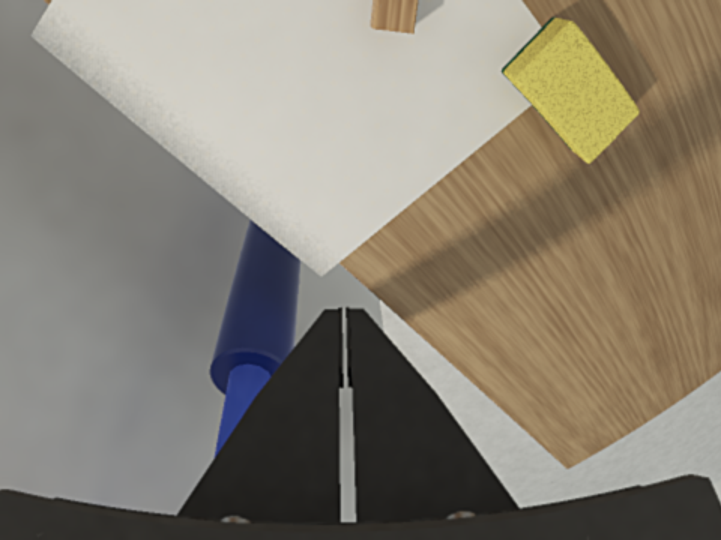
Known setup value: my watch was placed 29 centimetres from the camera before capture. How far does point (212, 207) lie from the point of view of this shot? 97.6 centimetres
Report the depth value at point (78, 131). 73.6 centimetres
